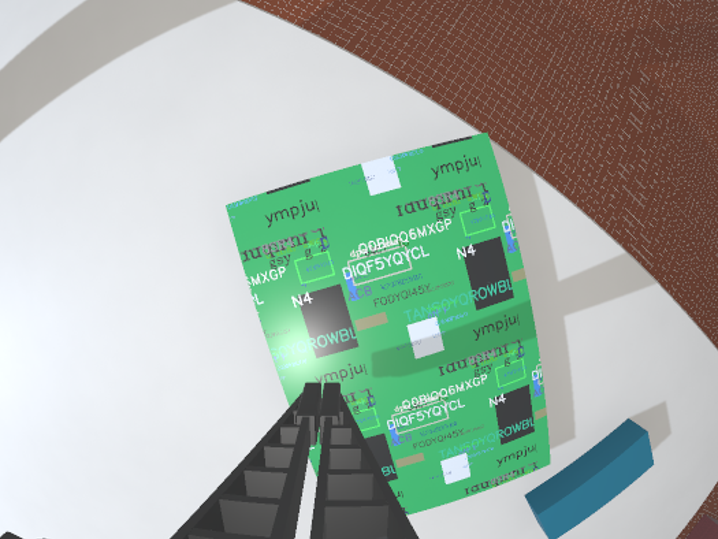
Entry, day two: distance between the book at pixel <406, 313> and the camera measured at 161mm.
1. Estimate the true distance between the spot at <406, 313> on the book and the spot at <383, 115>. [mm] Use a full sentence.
The segment joining the spot at <406, 313> on the book and the spot at <383, 115> has a length of 89mm.
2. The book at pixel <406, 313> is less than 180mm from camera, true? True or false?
true
